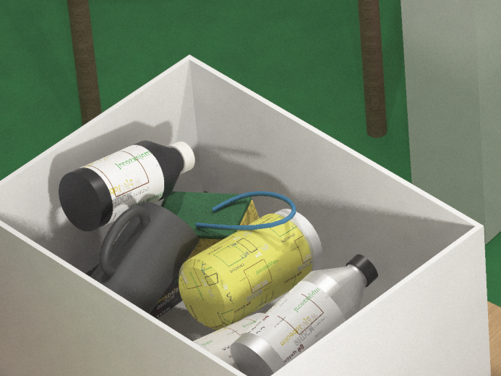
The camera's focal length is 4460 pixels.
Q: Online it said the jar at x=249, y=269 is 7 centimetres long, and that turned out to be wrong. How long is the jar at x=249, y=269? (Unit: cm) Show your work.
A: Distance ≈ 431.0 cm
Opposite edges: (186, 306), (315, 230)
Apparent size = √((315 − 186)² + (306 − 230)²) = 150 px
Physical size = distance × apparent size / focal length = 431.0 × 150 / 4460 = 14.5 cm
